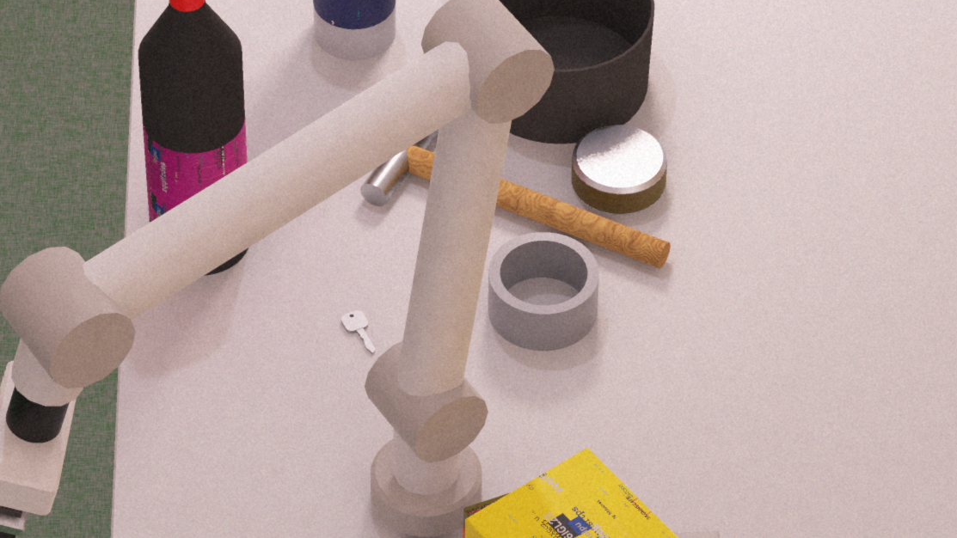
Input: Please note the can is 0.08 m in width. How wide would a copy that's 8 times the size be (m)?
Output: 0.64 m
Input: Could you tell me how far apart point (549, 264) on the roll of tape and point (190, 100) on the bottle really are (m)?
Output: 0.35 m
